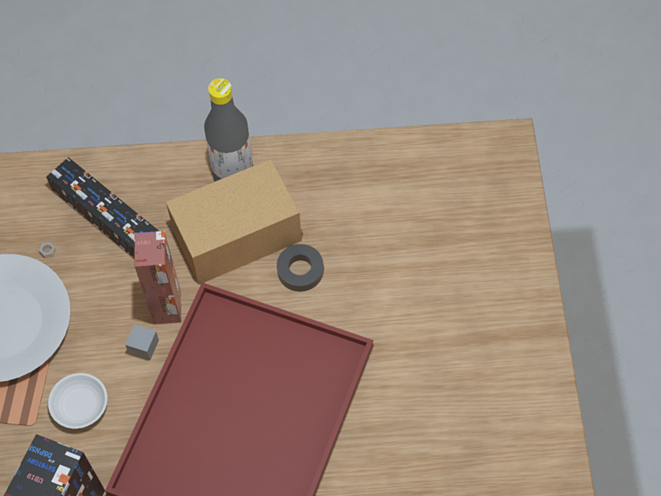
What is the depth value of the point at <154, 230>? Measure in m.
1.87 m
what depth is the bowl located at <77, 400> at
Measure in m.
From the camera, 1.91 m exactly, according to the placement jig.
1.91 m
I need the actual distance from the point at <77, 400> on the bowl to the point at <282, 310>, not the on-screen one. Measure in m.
0.32 m
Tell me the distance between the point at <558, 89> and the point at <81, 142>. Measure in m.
1.16 m
